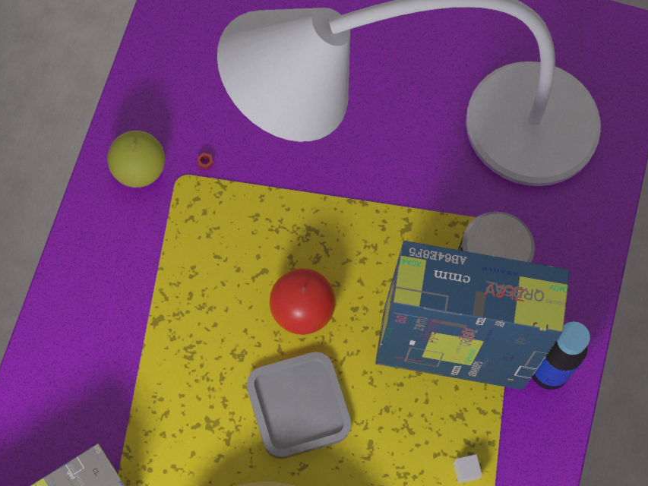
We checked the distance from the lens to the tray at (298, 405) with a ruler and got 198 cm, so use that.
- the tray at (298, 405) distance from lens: 198 cm
